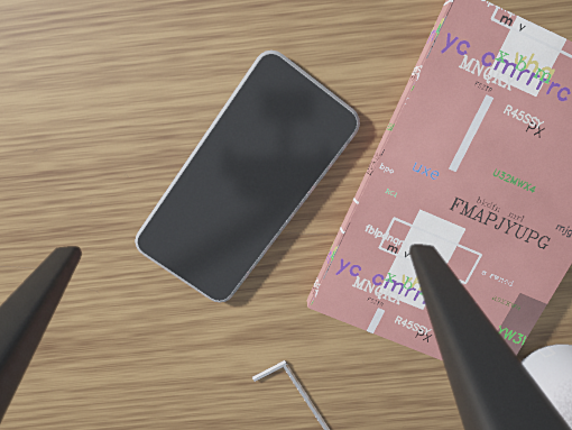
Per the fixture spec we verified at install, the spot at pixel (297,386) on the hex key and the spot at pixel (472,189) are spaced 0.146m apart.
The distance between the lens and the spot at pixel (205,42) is 0.219m.
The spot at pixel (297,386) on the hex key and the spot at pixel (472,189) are 0.146m apart.
